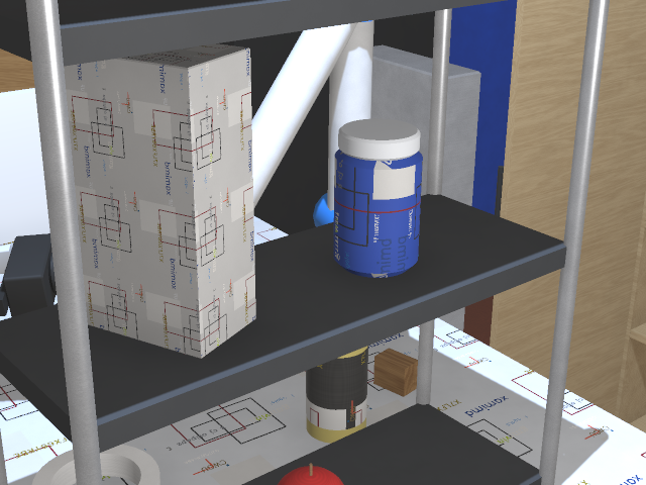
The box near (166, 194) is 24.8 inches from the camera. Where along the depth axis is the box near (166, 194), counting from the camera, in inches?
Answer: 24.8 inches
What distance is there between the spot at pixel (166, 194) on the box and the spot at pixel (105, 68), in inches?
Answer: 3.4 inches
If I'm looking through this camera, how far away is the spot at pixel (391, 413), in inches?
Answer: 41.9 inches
